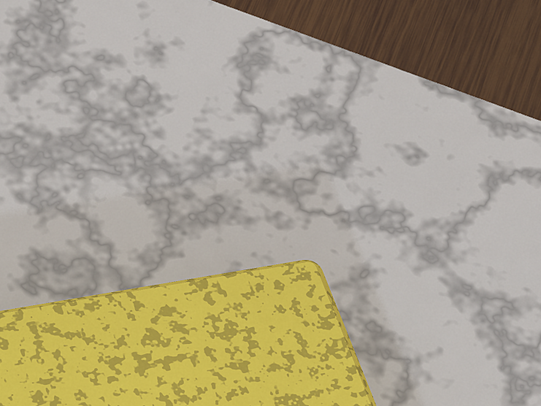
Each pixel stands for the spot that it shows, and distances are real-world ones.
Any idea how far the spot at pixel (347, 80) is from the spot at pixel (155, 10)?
0.051 metres
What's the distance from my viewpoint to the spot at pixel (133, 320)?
Around 0.681 metres.
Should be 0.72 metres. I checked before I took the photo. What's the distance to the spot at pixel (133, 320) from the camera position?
It's 0.72 metres, as stated.
